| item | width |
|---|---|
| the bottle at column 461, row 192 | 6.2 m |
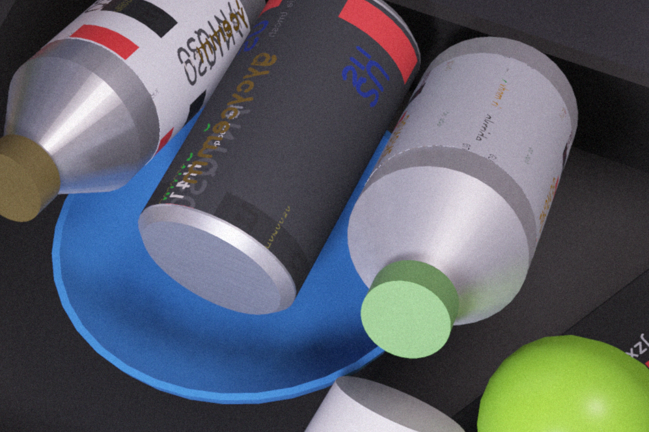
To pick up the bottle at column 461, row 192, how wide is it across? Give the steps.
6.2 m can't be right, so I'll go by the picture.
Distance from the camera ≈ 62.4 cm
Opposite edges: (379, 159), (539, 239)
Apparent size = √((539 - 379)² + (239 - 159)²) = 179 px
Focal length ≈ 1790 px
Physical size = distance from the camera · apparent size / focal length = 62.4 · 179 / 1790 = 6.2 cm
